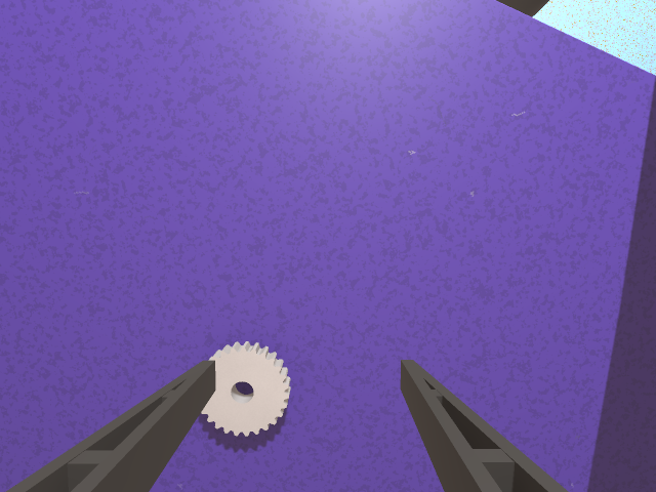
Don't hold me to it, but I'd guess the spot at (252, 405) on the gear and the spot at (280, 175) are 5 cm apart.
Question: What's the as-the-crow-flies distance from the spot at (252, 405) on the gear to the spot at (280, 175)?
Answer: 13 cm

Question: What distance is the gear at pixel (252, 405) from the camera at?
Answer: 16 cm

